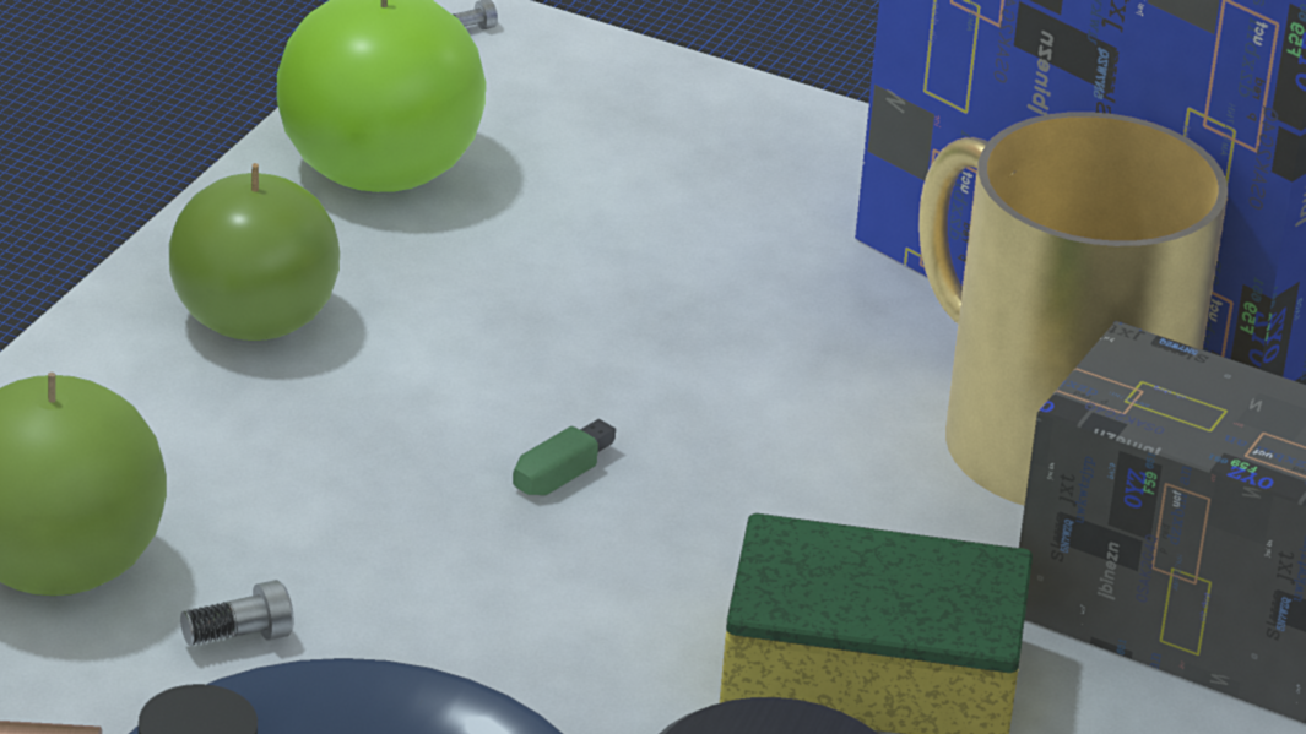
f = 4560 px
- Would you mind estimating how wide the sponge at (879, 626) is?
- I'd put it at 0.09 m.
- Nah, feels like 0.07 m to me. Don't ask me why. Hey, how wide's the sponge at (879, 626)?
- Around 0.09 m across.
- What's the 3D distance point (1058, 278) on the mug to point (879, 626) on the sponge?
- Estimated: 0.14 m.
